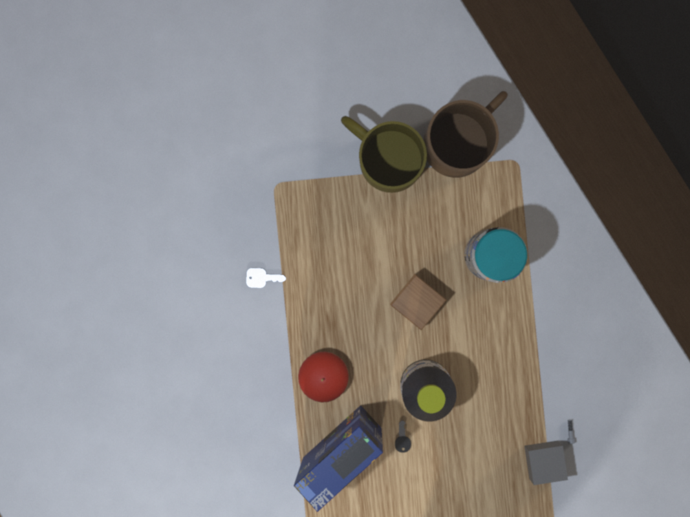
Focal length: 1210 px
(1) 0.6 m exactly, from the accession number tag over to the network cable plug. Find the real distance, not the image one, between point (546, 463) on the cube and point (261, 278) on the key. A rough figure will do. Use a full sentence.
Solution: The straight-line distance between point (546, 463) on the cube and point (261, 278) on the key is 0.4 m.
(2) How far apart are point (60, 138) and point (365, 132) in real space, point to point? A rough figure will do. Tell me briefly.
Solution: The straight-line distance between point (60, 138) and point (365, 132) is 0.4 m.
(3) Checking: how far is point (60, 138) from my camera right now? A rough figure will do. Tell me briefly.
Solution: In camera coordinates, point (60, 138) has a depth of 1.5 m.
